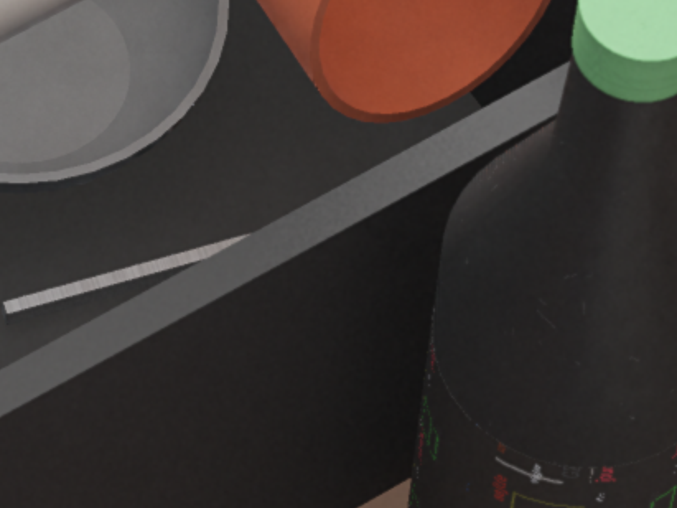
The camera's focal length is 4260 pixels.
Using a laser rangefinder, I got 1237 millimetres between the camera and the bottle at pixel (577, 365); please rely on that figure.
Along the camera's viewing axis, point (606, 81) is 1152 millimetres out.
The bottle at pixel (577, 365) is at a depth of 1237 millimetres.
